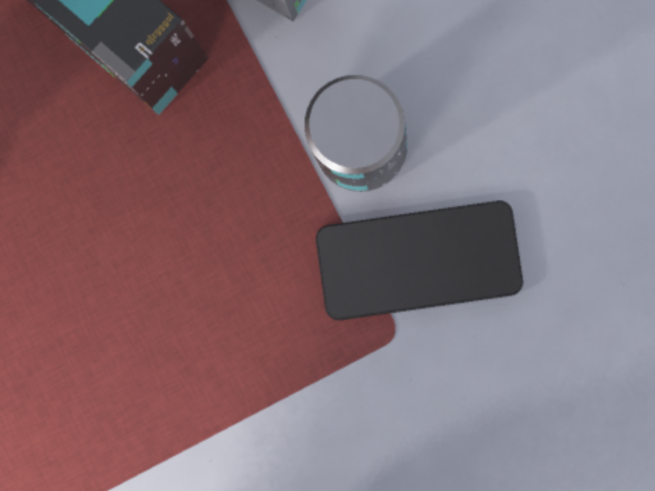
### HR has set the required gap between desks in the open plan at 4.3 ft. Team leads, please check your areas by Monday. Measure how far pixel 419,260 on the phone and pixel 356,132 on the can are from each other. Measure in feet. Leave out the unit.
0.5

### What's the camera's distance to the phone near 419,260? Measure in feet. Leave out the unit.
4.4

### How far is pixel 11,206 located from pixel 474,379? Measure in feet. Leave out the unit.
1.3

